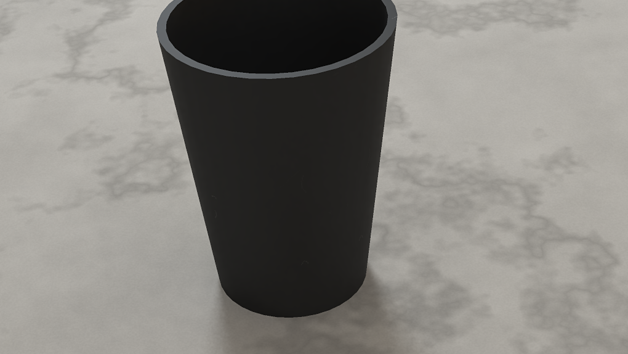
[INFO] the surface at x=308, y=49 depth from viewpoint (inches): 17.5
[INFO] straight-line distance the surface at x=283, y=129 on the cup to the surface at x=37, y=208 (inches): 6
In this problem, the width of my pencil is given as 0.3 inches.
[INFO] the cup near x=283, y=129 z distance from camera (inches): 15.1
